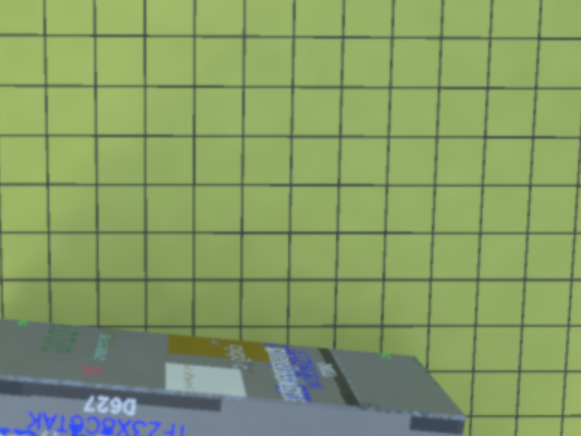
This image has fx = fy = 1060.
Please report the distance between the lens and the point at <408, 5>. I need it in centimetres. ~28.4 centimeters
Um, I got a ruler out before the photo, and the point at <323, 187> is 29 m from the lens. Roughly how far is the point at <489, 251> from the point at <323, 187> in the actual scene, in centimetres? ~4.9 centimeters
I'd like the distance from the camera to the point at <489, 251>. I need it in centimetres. ~29.5 centimeters
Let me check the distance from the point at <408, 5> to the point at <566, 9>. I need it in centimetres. ~4.2 centimeters
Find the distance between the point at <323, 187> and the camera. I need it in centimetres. 29 m can't be right. It looks like about 28.8 centimeters.
